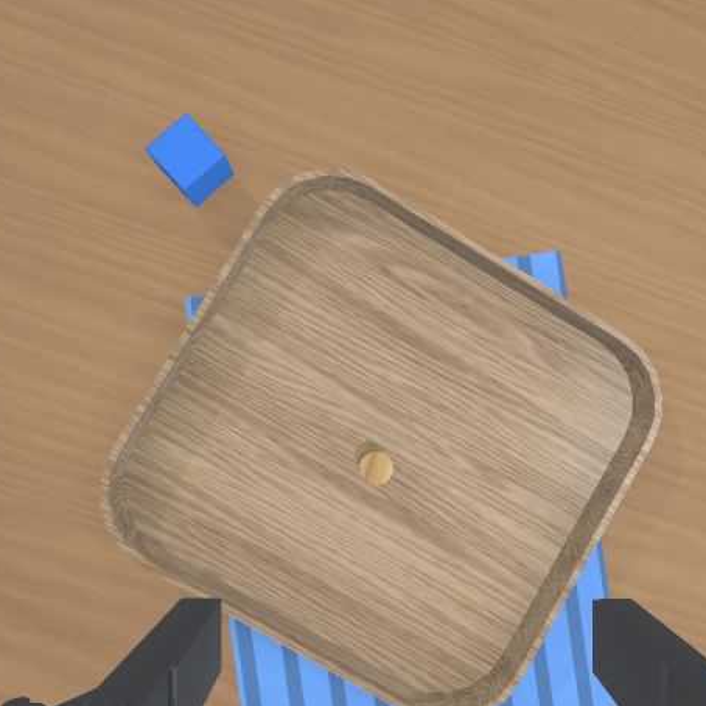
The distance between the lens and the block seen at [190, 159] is 34.3 centimeters.
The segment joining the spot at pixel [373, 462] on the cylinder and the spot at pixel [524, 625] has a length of 17.4 centimeters.
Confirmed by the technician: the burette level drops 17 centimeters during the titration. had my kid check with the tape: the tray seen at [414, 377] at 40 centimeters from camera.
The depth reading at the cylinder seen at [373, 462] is 33.4 centimeters.
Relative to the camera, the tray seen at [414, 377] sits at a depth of 40 centimeters.
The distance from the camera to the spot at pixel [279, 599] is 38.6 centimeters.
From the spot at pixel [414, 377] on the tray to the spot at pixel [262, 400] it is 11.7 centimeters.
